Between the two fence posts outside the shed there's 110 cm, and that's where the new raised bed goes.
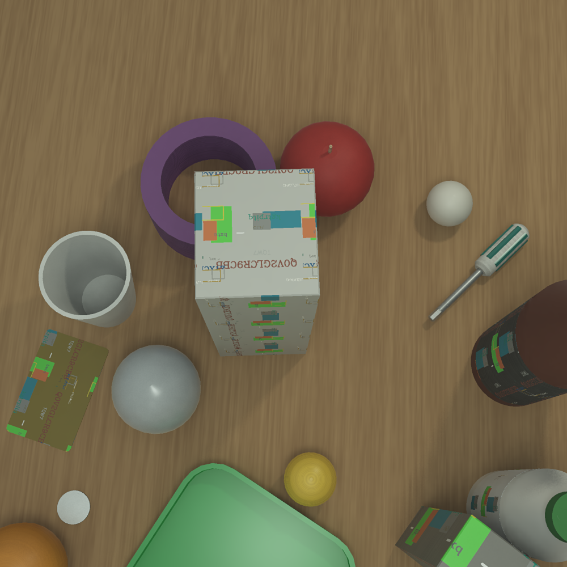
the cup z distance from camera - 64 cm.
